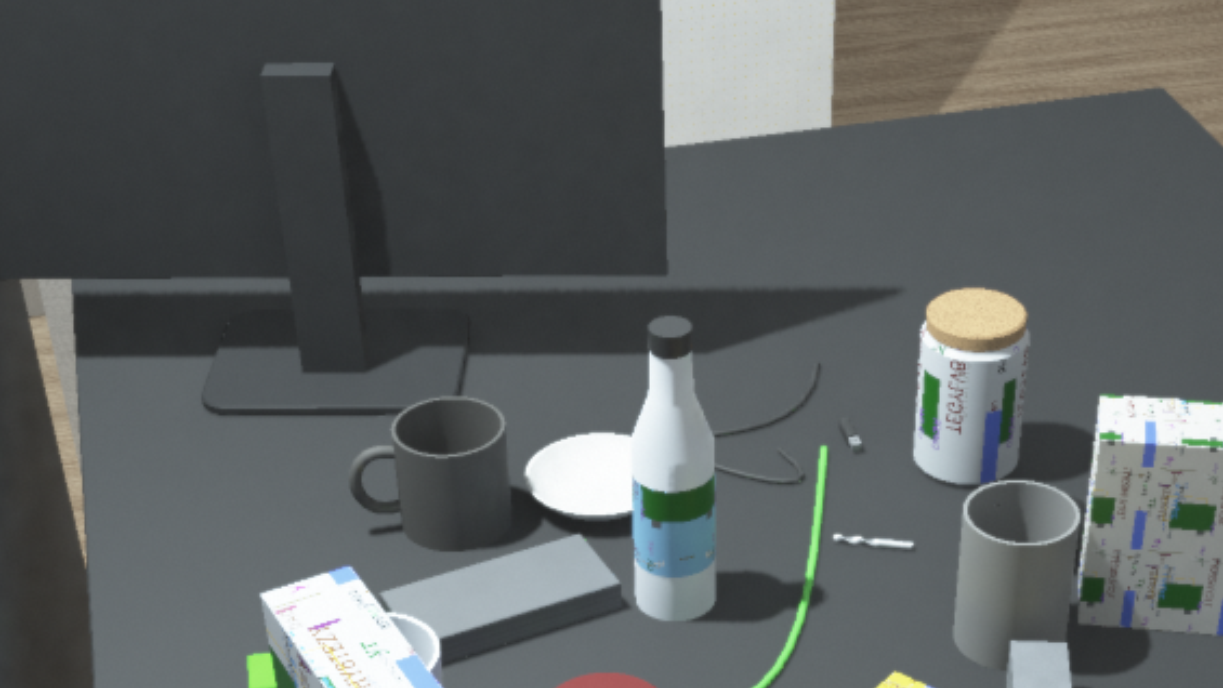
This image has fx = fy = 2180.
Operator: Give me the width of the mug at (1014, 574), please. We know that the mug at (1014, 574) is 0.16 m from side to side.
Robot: 0.16 m
